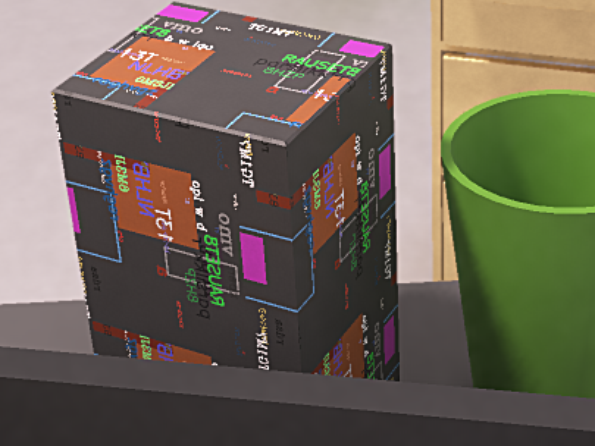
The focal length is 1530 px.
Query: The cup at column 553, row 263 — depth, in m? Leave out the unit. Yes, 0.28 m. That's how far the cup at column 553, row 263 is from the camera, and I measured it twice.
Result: 0.28
